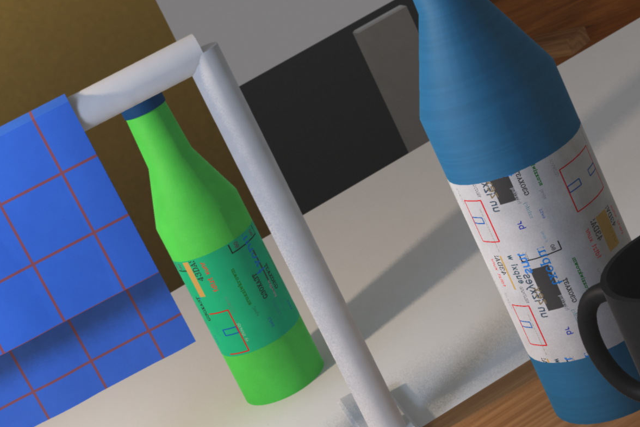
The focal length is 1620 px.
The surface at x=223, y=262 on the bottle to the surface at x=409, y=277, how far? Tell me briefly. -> Around 18.4cm.
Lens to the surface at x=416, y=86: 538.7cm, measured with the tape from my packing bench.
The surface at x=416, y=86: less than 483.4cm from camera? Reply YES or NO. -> NO
